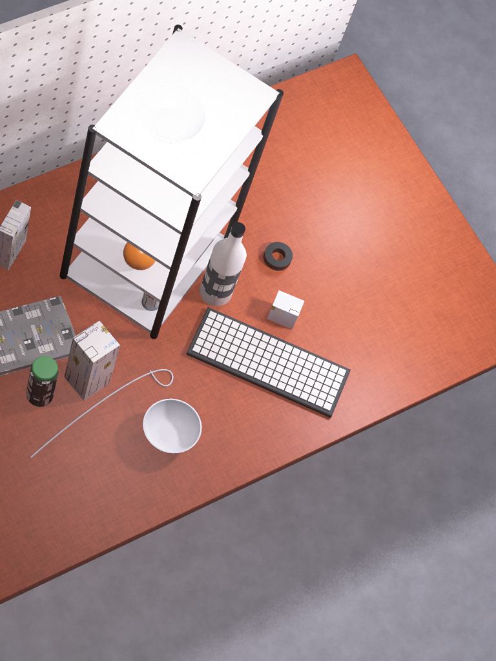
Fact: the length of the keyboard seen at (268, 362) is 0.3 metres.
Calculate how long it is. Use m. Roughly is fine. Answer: 0.3
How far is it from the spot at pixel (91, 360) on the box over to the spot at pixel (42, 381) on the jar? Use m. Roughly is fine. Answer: 0.1
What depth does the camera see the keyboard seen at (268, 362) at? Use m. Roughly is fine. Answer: 3.5
